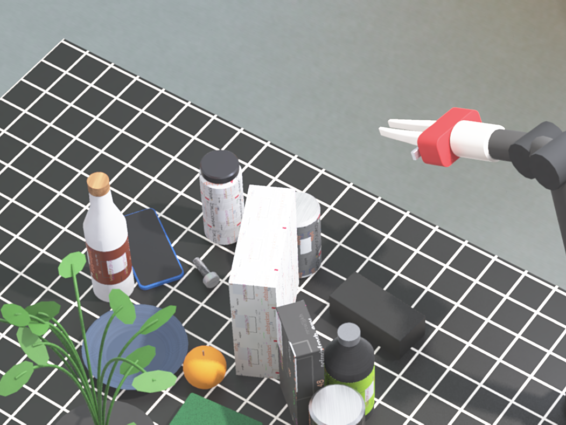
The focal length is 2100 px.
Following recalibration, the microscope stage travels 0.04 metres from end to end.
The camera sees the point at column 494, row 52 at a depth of 4.49 metres.
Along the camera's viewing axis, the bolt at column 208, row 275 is 3.02 metres out.
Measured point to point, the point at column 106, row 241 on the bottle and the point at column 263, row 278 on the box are 0.26 metres apart.
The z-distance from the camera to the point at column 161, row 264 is 3.06 metres.
